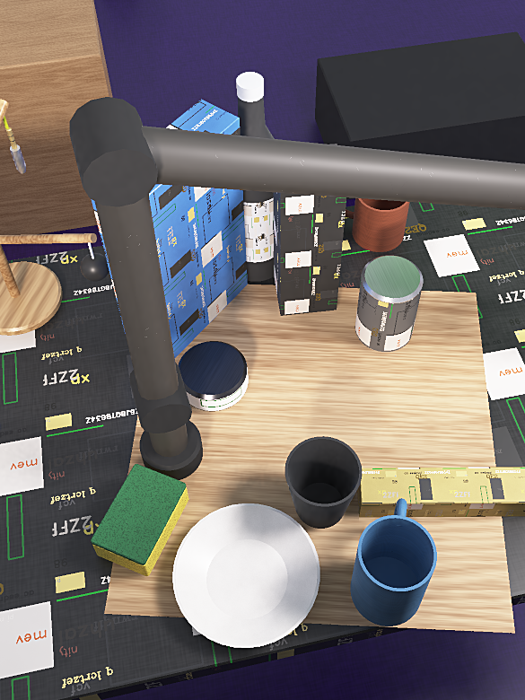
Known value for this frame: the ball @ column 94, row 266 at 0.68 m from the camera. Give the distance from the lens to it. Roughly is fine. 0.68 m
